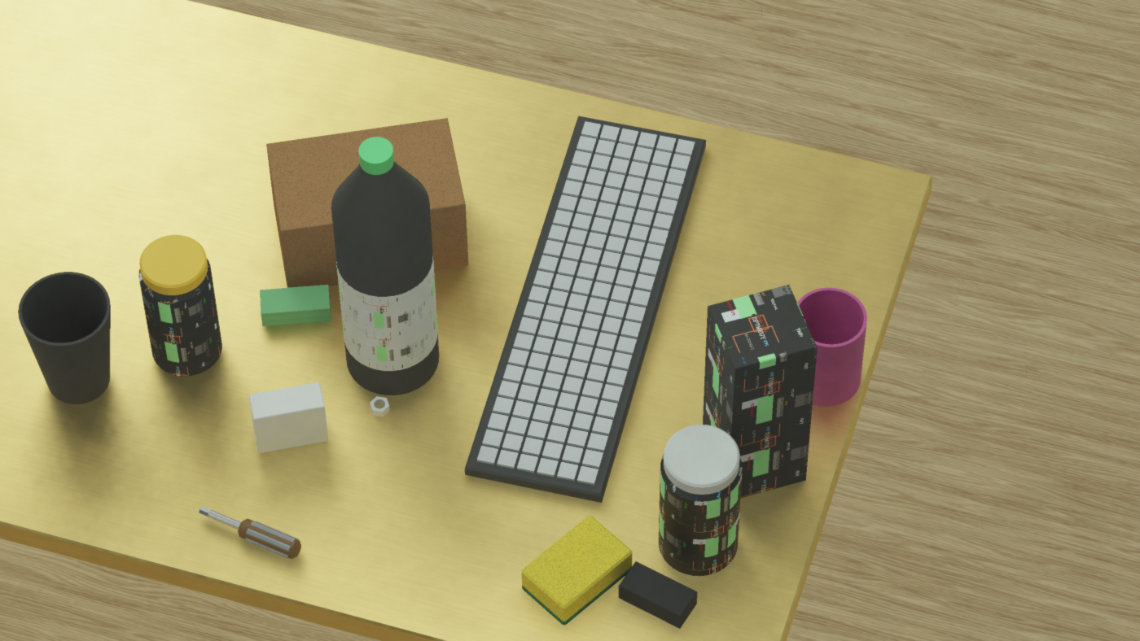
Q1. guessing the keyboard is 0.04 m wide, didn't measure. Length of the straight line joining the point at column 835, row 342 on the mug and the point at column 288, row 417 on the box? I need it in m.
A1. around 0.52 m

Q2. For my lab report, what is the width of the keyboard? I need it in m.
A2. around 0.13 m

